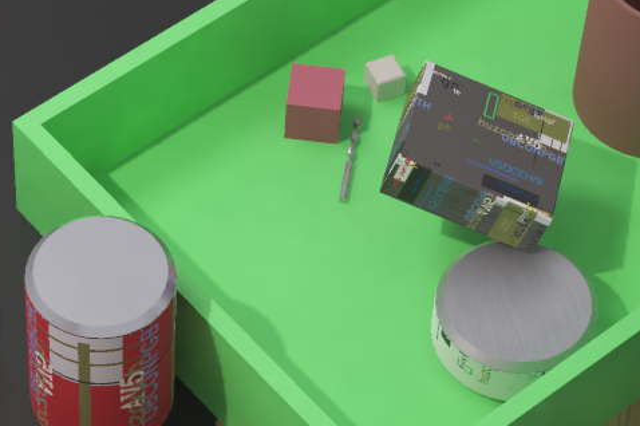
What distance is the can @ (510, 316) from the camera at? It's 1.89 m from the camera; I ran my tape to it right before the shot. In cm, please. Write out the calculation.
Distance: about 189.0 cm (from the question)
So the depth is 189.0 cm.
